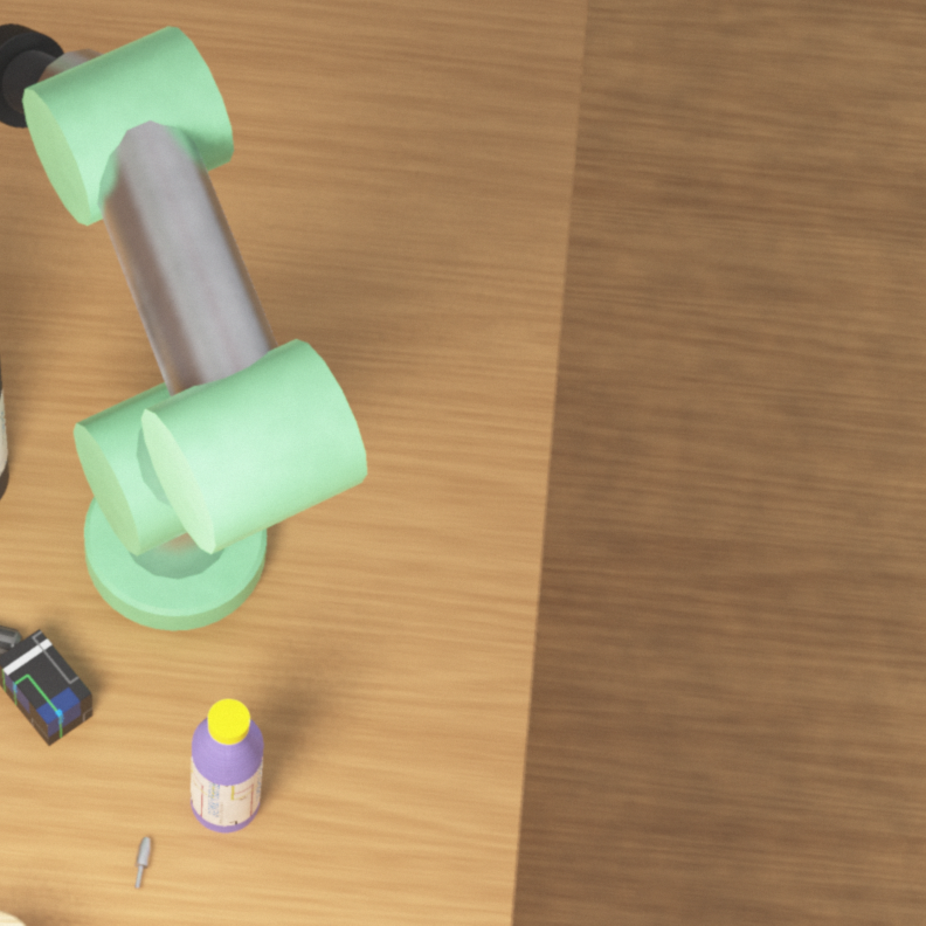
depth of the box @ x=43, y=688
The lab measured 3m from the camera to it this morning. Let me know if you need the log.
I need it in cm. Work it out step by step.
Depth = 300.0 cm, as given
Answer: 300.0 cm
